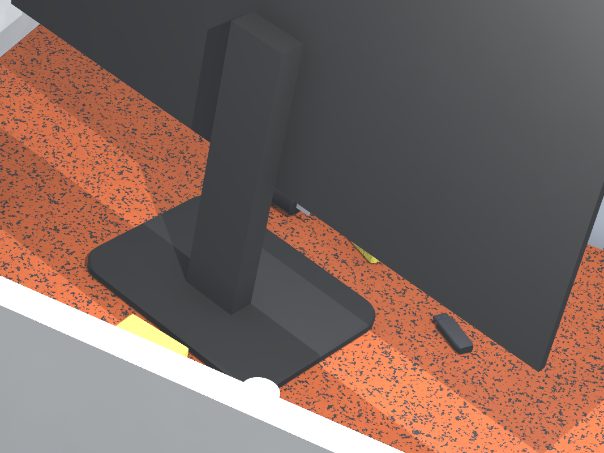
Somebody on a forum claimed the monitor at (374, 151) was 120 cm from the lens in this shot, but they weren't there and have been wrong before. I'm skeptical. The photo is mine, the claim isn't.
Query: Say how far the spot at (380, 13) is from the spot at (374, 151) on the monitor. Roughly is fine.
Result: Approx. 12 cm
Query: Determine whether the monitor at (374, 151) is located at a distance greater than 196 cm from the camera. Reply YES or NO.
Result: NO
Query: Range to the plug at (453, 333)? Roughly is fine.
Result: Approx. 160 cm
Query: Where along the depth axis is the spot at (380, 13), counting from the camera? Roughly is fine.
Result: Approx. 136 cm
